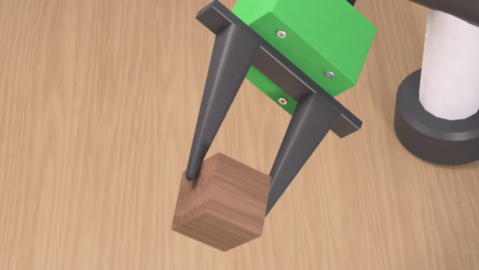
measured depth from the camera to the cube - 50 cm.
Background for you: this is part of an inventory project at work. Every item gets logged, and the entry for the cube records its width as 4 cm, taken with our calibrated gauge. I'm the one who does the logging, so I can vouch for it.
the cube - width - 4 cm.
